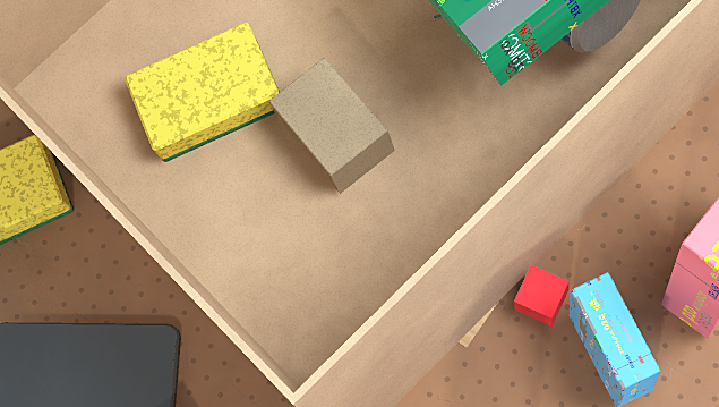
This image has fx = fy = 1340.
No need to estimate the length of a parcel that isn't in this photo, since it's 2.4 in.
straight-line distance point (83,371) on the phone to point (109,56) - 9.9 in
